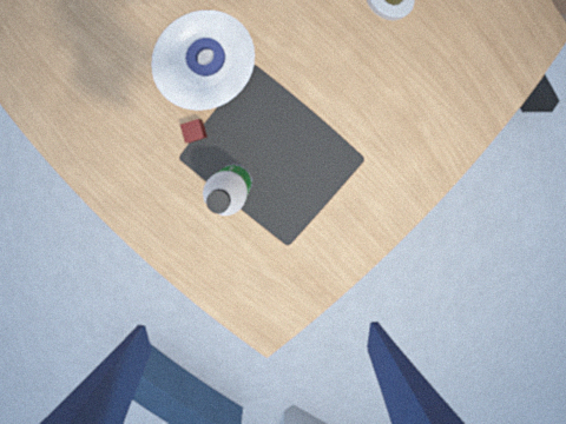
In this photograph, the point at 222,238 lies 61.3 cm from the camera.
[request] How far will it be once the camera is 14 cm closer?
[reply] 47.3 cm.
